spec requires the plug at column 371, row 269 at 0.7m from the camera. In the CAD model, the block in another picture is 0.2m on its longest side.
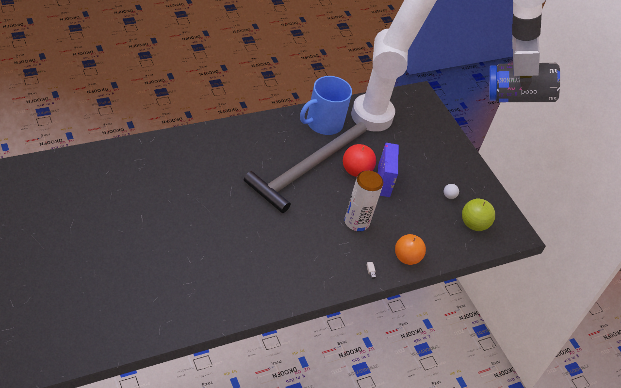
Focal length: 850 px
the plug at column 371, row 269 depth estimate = 1.6m
